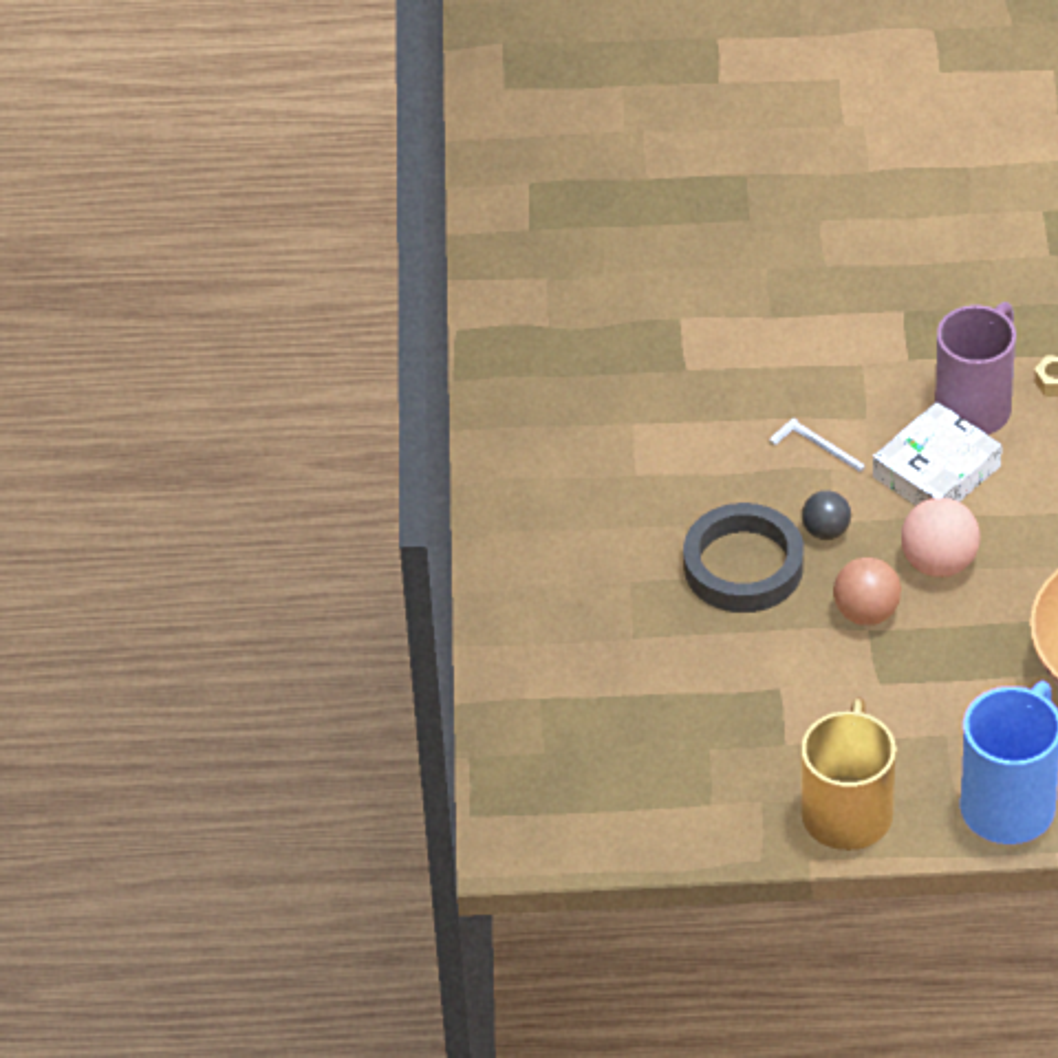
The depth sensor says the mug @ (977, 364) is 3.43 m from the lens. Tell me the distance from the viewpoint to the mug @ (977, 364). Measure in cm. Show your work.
Distance ≈ 343.0 cm (as stated)
No estimate is needed, so the answer is 343.0 cm.
